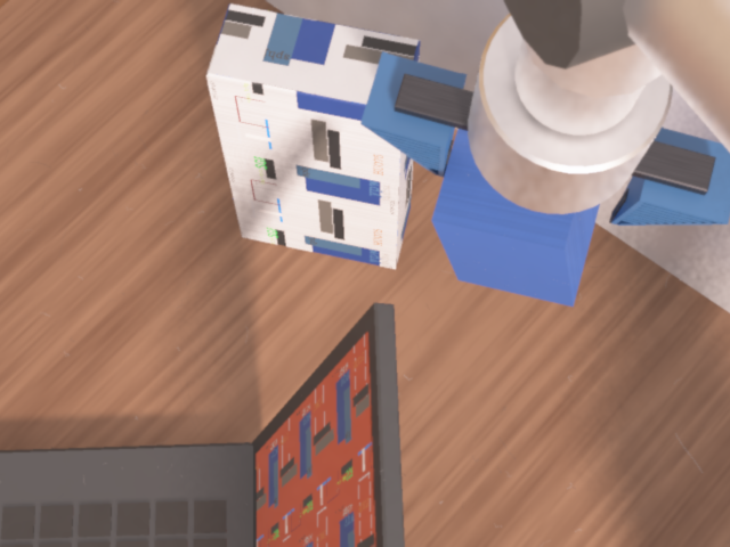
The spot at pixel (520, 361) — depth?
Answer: 70.2 centimetres
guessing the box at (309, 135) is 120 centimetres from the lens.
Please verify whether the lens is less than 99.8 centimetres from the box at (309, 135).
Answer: Yep
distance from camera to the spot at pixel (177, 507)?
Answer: 66 centimetres
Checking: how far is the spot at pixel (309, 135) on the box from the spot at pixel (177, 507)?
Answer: 20 centimetres
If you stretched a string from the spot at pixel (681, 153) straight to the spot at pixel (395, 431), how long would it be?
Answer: 14.5 centimetres
